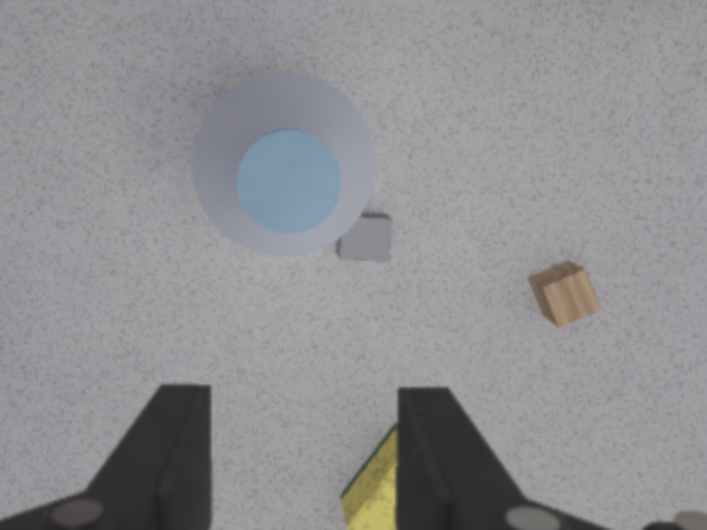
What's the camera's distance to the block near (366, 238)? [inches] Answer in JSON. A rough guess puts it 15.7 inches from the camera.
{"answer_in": 16.1}
